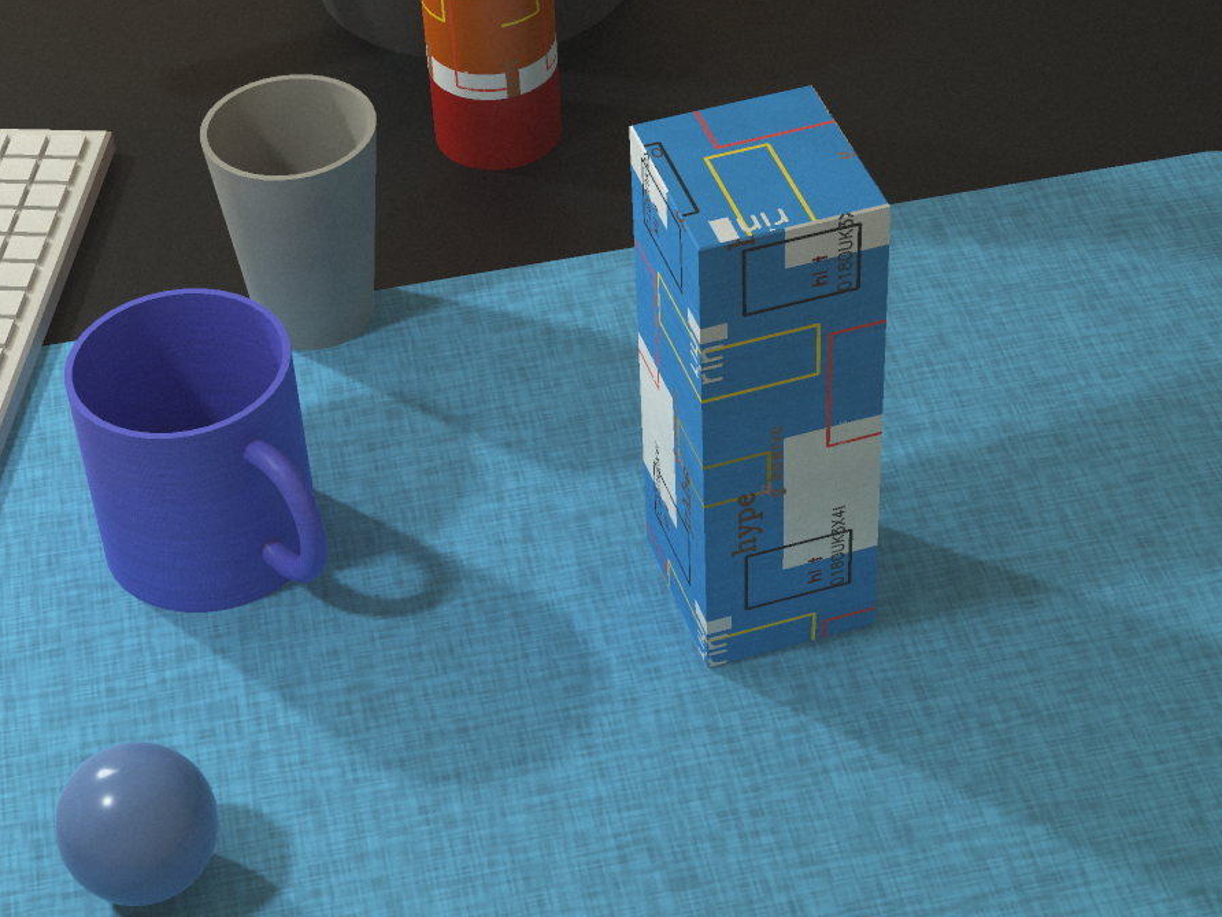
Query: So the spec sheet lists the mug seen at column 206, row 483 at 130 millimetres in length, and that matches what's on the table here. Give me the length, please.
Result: 130 millimetres
